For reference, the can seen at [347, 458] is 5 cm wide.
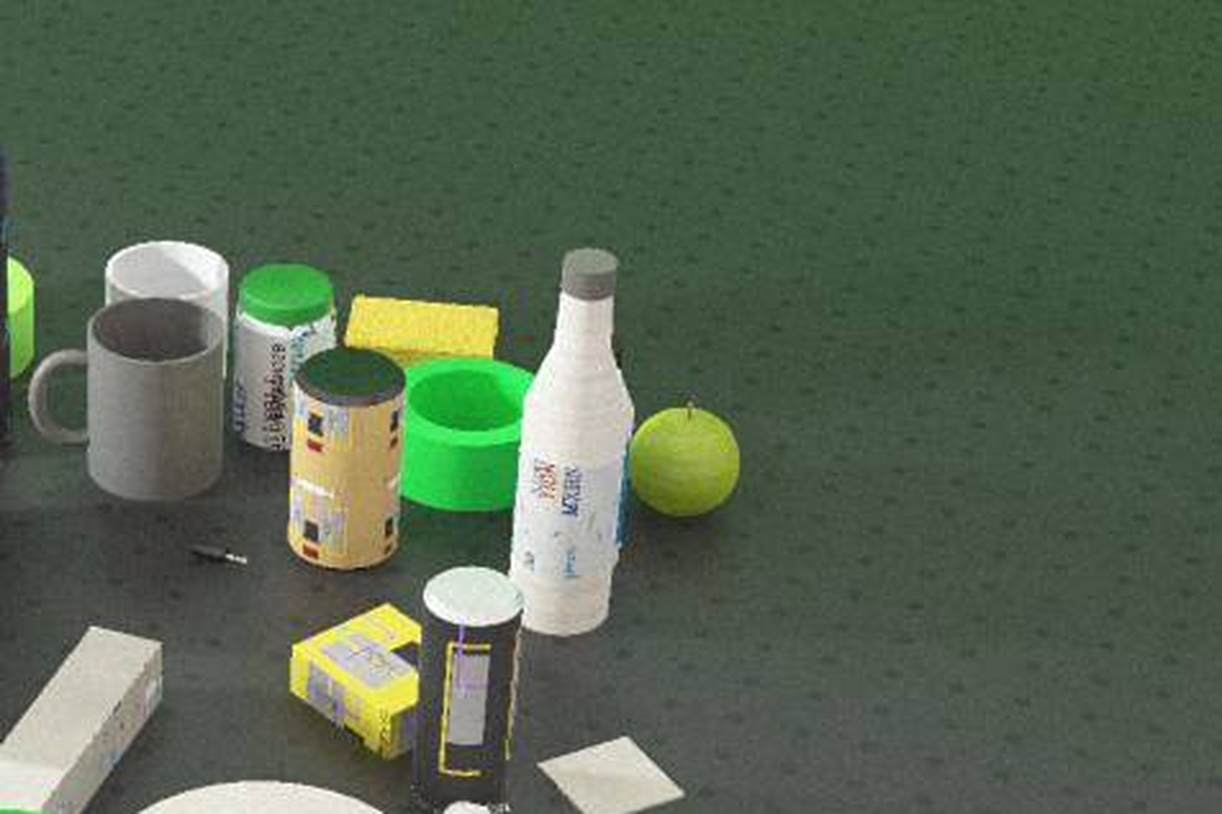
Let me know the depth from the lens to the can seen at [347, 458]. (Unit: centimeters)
150 cm
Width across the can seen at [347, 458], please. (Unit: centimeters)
5 cm
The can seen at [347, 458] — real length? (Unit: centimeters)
10 cm
